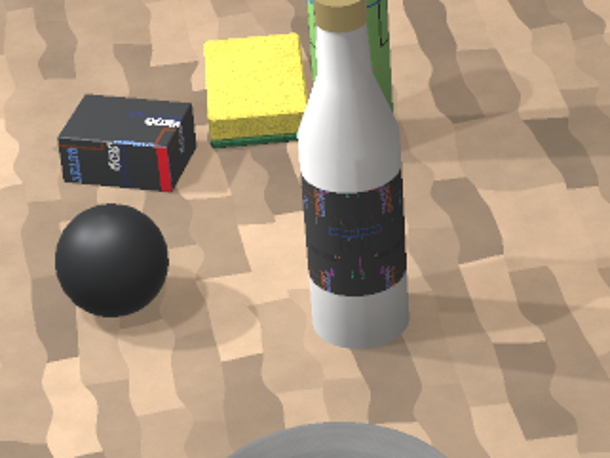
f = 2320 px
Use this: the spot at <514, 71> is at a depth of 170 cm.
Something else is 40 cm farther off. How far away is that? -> It works out to 210 cm.
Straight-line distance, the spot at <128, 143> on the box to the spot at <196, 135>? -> Straight-line distance, the spot at <128, 143> on the box to the spot at <196, 135>: 9 cm.
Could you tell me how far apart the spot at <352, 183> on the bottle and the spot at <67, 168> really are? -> Measured point to point, the spot at <352, 183> on the bottle and the spot at <67, 168> are 31 cm apart.
